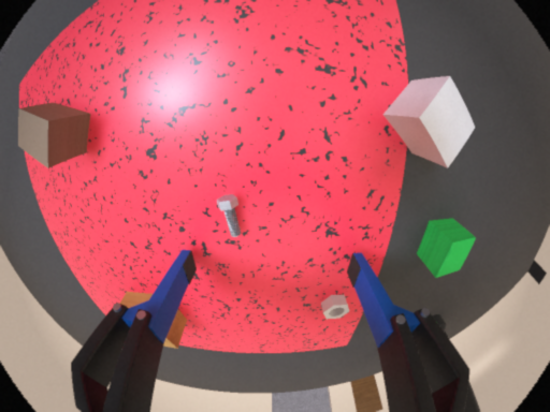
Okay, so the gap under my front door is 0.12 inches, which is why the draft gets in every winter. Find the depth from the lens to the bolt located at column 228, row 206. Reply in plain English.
It's about 3.6 inches away.
